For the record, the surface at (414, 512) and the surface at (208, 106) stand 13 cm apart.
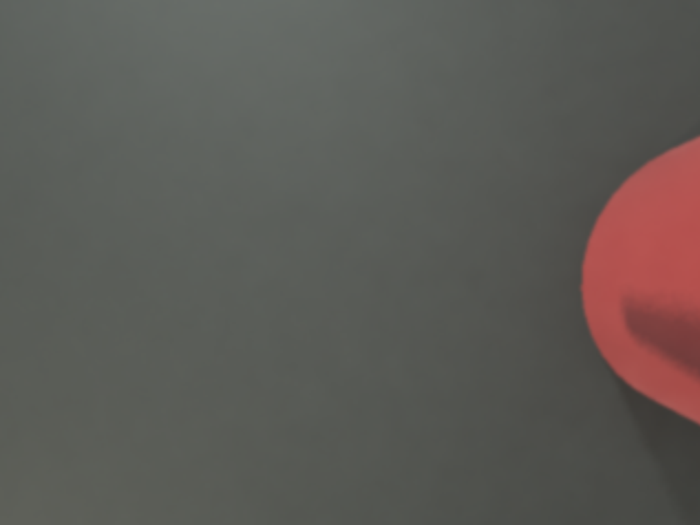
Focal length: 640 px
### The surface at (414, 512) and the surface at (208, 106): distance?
13 cm

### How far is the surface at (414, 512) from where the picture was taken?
About 18.3 cm

